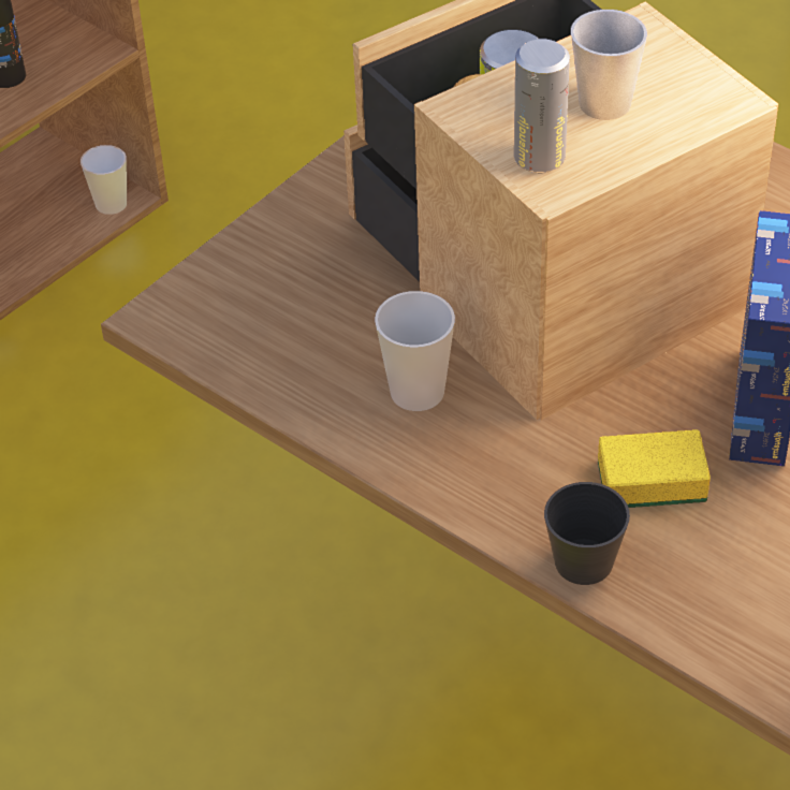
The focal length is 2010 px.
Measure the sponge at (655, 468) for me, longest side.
Roughly 0.11 m
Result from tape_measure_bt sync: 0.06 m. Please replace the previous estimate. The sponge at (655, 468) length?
0.06 m
